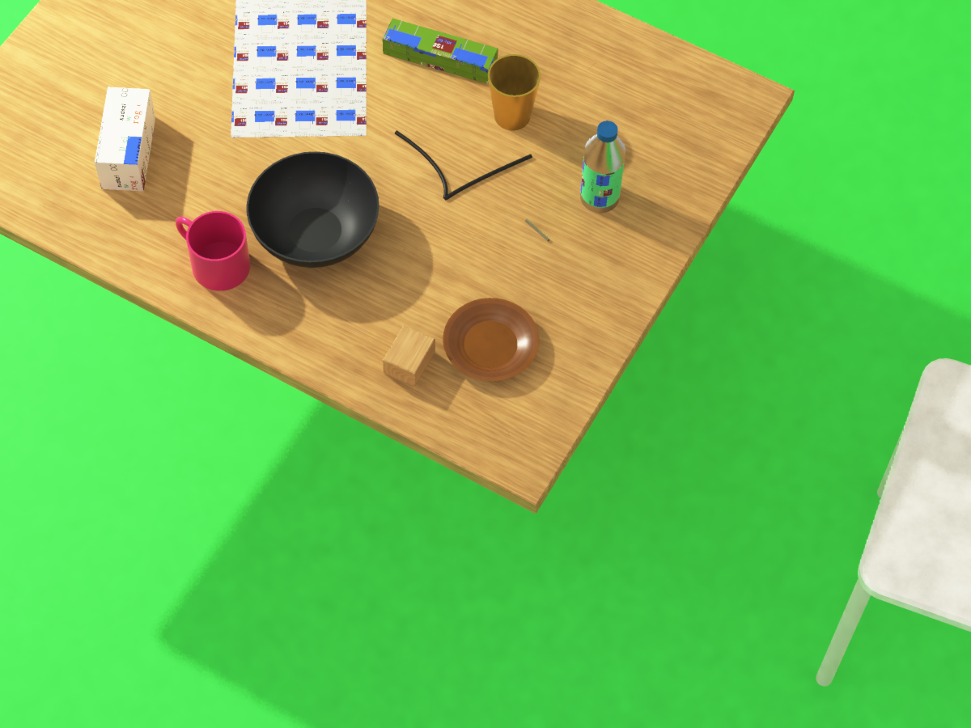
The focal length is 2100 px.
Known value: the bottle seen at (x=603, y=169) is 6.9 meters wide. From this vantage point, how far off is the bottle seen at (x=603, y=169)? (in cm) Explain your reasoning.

6.9 meters can't be right, so I'll go by the picture.
True span ≈ 5.9 cm
Edge pixels: (583, 164), (623, 168)
Apparent span = √((623 - 583)² + (168 - 164)²) = 40 px
Depth = focal length · true span / apparent span = 2100 · 5.9 / 40 = 309.8 cm
